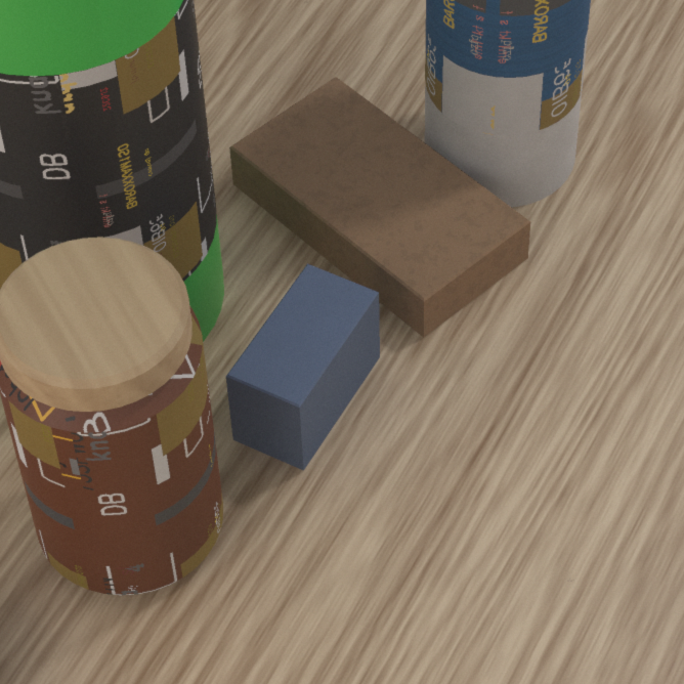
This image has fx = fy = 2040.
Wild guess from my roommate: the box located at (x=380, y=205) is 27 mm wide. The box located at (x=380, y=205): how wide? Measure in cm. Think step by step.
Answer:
Depth ≈ 77.2 cm
Edges: (331, 261), (425, 144)
Size in the image = sqrt((425 - 331)^2 + (261 - 144)^2) = 150 px
True size = depth * size in the image / focal length = 77.2 * 150 / 2040 = 5.7 cm
